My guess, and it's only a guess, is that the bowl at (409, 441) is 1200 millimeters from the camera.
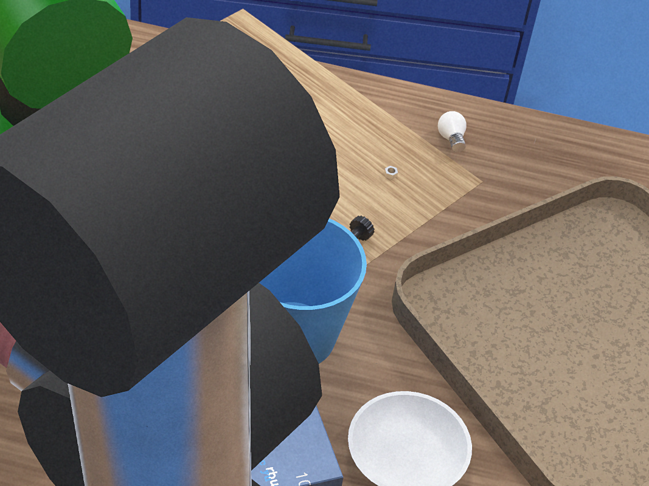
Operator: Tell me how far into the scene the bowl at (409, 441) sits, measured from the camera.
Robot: 912 millimeters
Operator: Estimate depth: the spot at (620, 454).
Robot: 921 millimeters
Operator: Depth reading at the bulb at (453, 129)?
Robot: 1107 millimeters
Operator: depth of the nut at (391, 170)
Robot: 1091 millimeters
